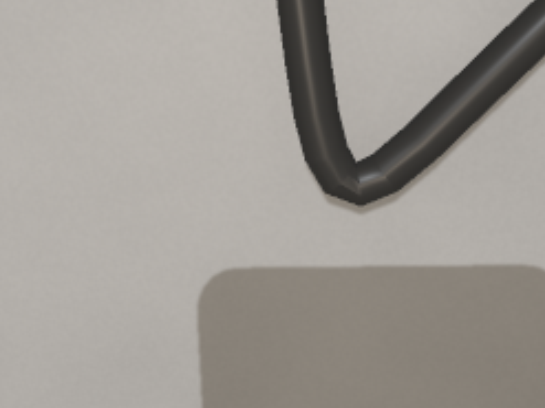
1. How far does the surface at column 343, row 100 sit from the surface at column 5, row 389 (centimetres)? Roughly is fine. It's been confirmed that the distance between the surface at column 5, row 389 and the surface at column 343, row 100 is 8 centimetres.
It comes to 8 centimetres.
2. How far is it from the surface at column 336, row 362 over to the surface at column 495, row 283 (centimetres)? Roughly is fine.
I get 3 centimetres.
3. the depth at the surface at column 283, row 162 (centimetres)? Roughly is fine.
12 centimetres.
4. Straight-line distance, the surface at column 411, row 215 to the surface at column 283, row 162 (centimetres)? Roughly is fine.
Straight line: 2 centimetres.
